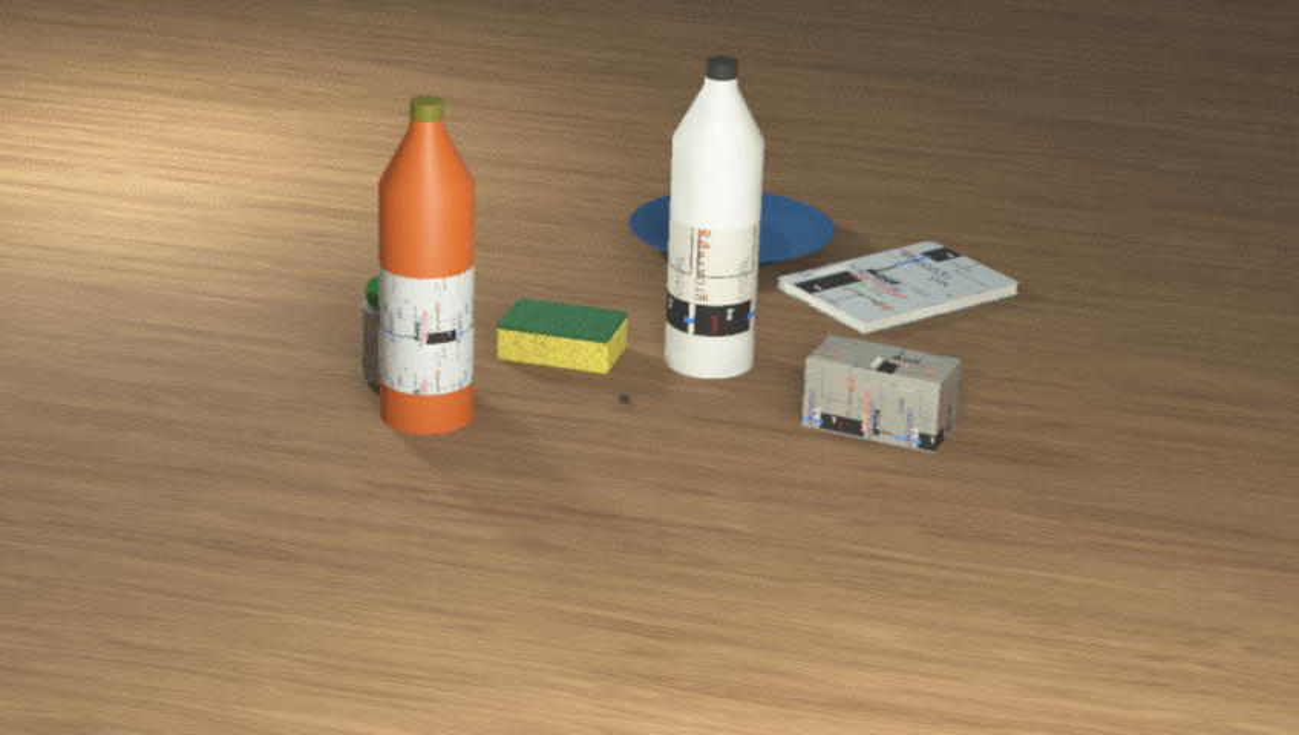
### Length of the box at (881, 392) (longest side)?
Around 14 cm.

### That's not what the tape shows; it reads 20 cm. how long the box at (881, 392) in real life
20 cm.

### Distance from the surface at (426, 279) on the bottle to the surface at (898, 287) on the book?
Around 85 cm.

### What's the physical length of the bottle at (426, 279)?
Around 44 cm.

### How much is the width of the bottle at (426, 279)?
Around 12 cm.

